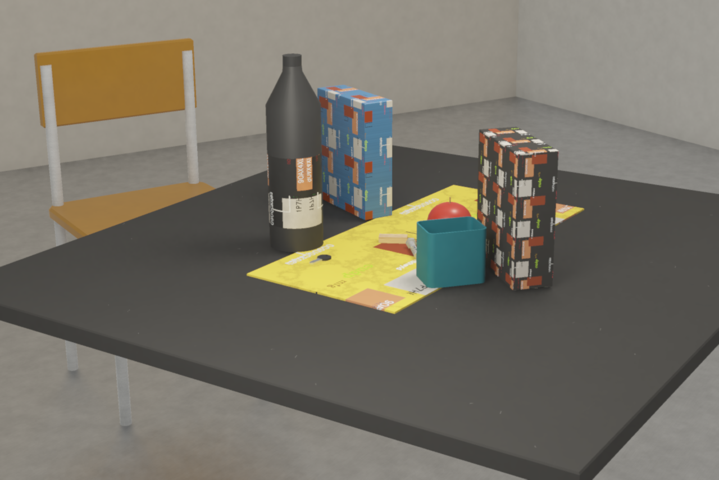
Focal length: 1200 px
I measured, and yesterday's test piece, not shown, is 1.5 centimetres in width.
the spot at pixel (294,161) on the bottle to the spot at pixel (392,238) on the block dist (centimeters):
22
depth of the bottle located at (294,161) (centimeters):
188
